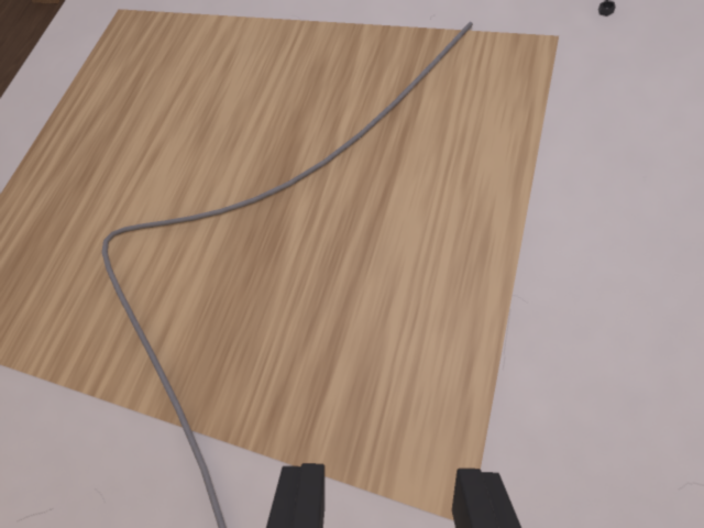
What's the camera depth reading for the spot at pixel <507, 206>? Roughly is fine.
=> It's roughly 11 inches from the lens.
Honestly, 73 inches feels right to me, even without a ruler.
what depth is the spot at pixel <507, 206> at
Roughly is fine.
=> 11 inches or so.
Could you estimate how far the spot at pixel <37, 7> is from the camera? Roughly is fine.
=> The spot at pixel <37, 7> sits about 81 inches away.
